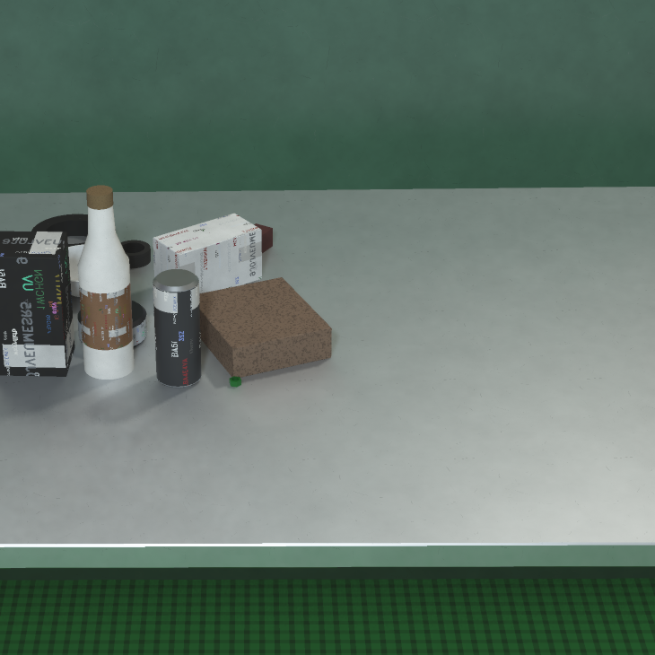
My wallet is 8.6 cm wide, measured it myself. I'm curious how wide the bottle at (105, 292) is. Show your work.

Depth ≈ 198.0 cm
Edges: (79, 283), (129, 280)
Span in pixels = √((129 − 79)² + (283 − 280)²) = 50 px
Focal length ≈ 1710 px
Actual span = depth × span in pixels / focal length = 198.0 × 50 / 1710 = 5.8 cm
